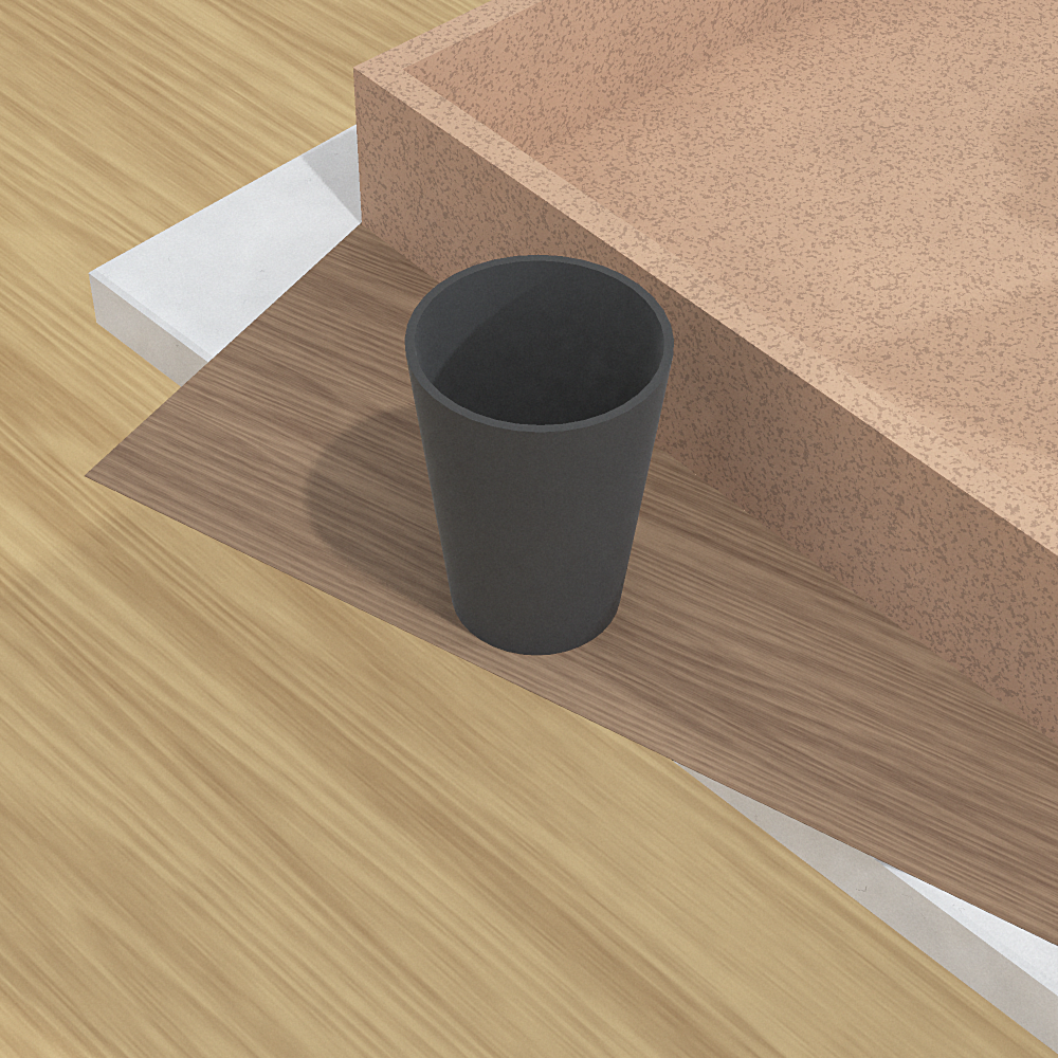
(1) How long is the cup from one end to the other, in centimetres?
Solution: 13
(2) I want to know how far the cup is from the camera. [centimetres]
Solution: 70.5
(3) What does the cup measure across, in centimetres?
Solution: 7.3
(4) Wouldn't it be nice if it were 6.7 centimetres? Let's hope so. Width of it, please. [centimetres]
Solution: 7.3
